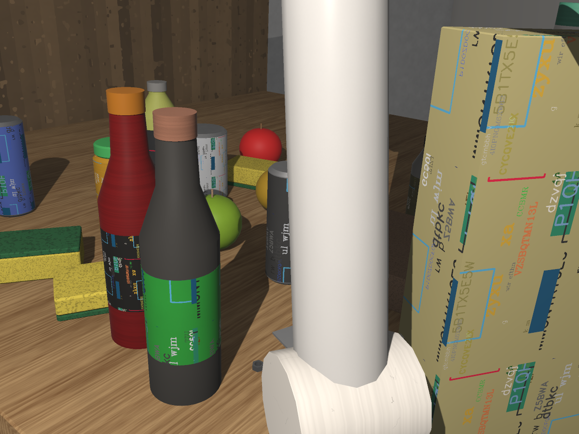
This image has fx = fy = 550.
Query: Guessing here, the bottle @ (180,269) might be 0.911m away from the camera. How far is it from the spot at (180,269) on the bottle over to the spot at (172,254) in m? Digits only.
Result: 0.013
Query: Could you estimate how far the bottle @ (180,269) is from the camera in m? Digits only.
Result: 0.39
